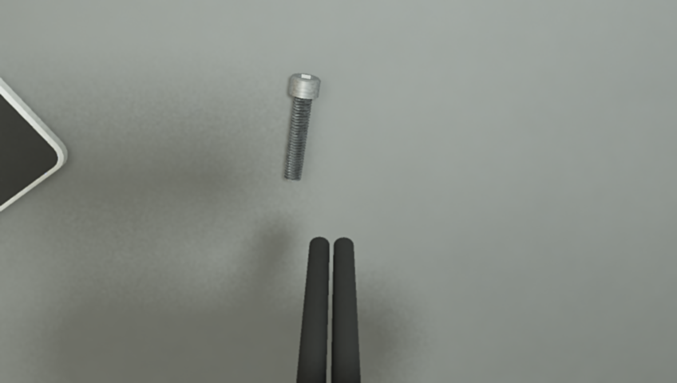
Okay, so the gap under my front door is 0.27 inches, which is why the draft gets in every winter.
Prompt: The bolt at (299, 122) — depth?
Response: 10.3 inches

